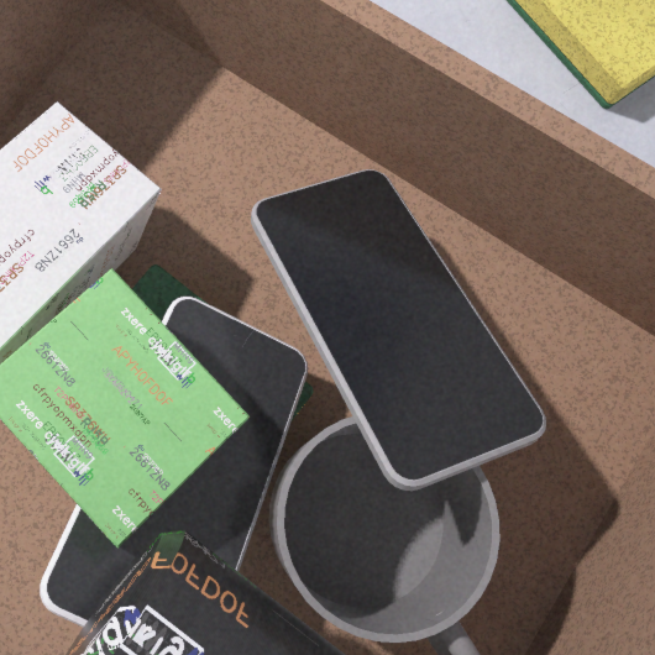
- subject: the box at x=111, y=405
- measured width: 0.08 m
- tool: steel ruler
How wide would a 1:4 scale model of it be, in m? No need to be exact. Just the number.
0.02
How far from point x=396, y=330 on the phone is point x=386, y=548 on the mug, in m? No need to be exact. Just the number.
0.12
